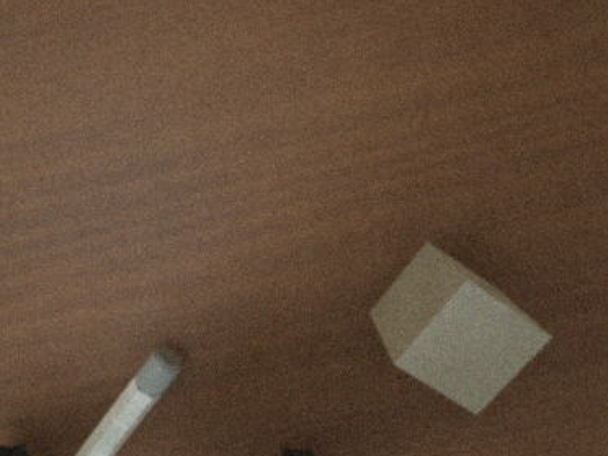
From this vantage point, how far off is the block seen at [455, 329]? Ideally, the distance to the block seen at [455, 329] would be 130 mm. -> 114 mm or so.
